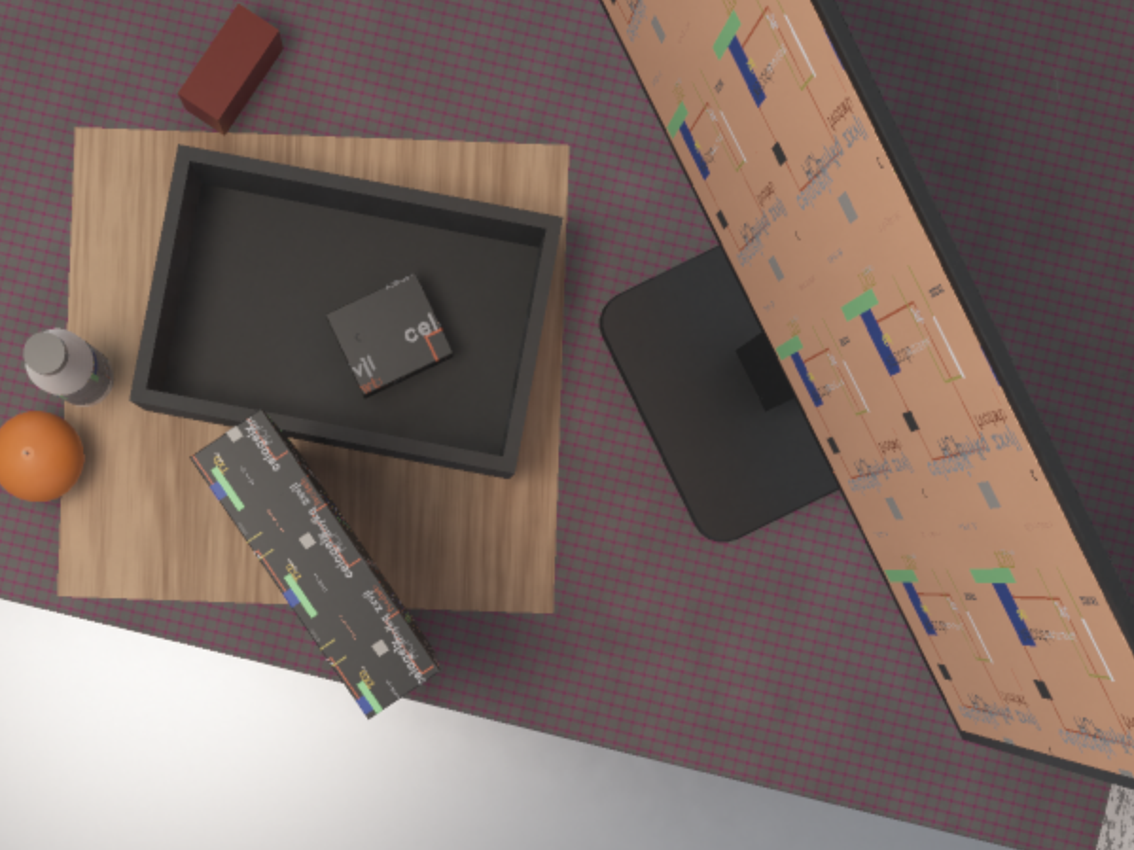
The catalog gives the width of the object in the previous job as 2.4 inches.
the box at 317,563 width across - 2.3 inches
